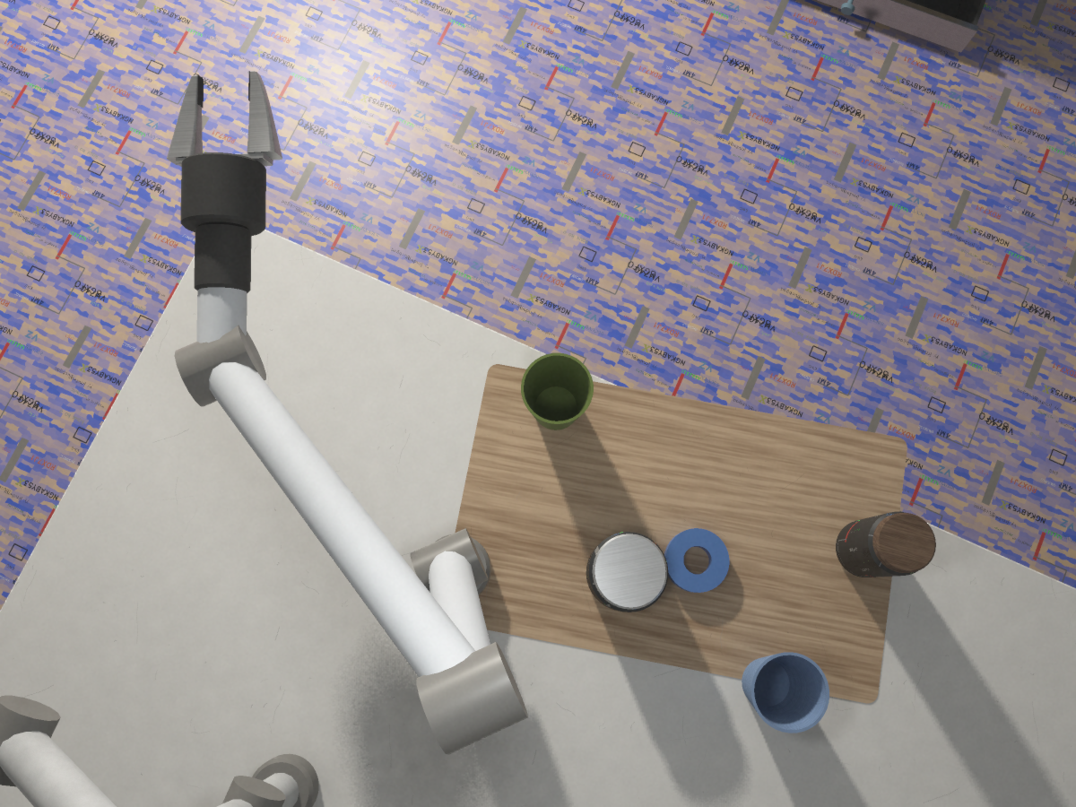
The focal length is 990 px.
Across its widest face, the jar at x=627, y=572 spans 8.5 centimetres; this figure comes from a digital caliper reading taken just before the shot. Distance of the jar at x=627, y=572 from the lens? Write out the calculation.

Physical size = 8.5 cm (from the question)
Endpoints: (586, 572), (667, 572)
Size in the image = 667 − 586 = 81 px
Depth = focal length × physical size ÷ size in the image = 990 × 8.5 ÷ 81 = 103.9 cm
